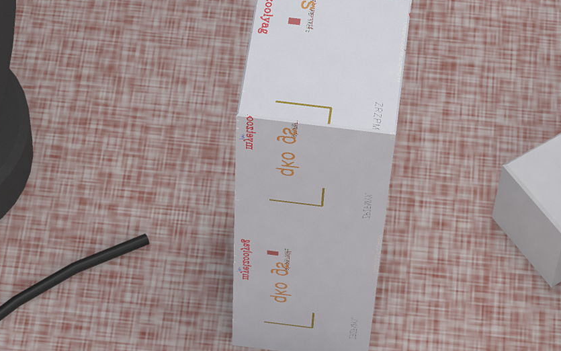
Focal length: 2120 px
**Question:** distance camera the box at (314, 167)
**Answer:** around 87.5 cm

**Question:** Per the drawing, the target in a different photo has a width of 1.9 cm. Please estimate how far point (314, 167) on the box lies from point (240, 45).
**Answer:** around 24.4 cm

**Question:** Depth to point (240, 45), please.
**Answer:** around 110.8 cm

